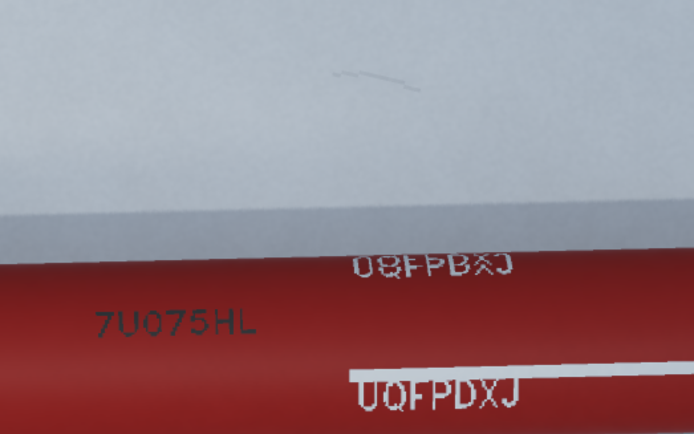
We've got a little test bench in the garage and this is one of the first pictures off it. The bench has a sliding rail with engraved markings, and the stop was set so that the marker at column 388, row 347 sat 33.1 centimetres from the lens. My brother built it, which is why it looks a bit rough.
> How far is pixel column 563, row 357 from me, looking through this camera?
About 33.2 centimetres
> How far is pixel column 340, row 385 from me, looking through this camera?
About 33.1 centimetres
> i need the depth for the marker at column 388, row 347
33.1 centimetres
